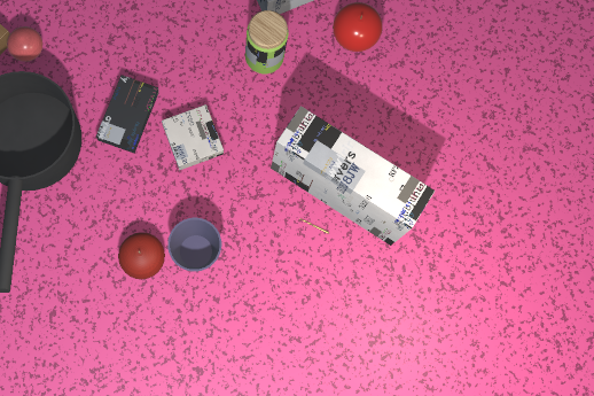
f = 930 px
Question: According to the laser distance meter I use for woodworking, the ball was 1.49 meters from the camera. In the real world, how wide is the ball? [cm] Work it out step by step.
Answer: Depth ≈ 149.0 cm (from the question)
Endpoints: (7, 44), (41, 44)
Apparent span = 41 - 7 = 34 px
True span = depth · apparent span / focal length = 149.0 · 34 / 930 = 5.4 cm
